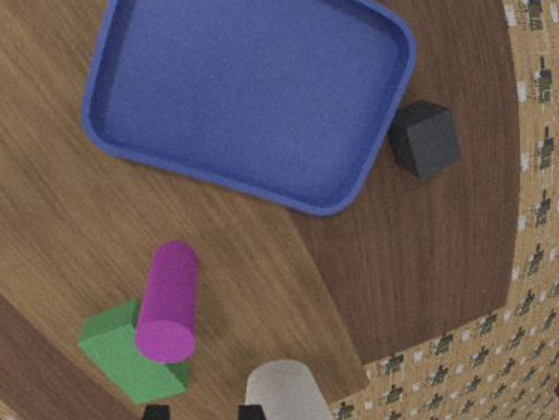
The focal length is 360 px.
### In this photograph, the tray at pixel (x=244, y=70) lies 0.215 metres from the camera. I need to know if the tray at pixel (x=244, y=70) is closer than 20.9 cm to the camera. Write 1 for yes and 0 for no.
0

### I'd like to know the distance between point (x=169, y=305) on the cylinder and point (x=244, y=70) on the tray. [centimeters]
14.9 cm

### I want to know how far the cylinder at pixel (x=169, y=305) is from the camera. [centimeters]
18.9 cm

